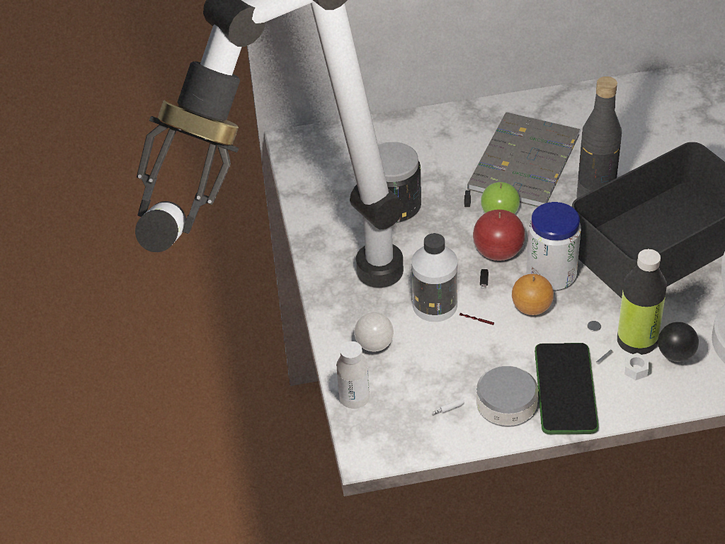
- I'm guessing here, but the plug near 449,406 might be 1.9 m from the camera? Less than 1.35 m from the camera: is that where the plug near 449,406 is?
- no
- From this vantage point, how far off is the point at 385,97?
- 2.42 m or so.
